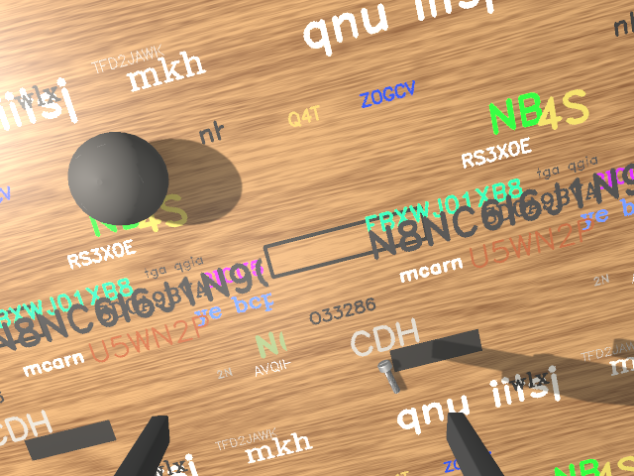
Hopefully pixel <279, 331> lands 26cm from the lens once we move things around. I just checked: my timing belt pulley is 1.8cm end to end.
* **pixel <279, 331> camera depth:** 26.3cm
